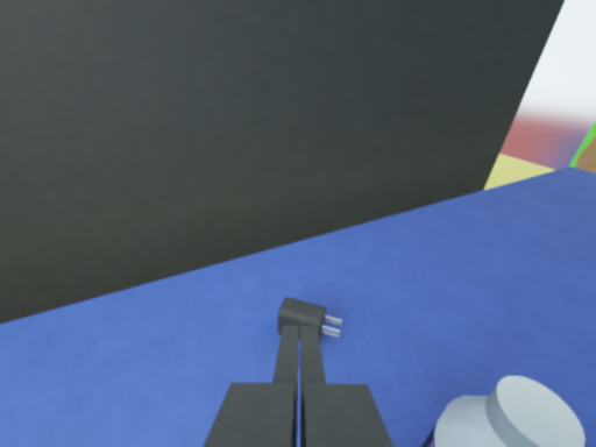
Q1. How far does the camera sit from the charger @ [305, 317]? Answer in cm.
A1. It's about 26.6 centimetres away.

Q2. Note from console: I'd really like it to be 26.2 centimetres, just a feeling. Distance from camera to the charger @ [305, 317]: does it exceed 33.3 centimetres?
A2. no

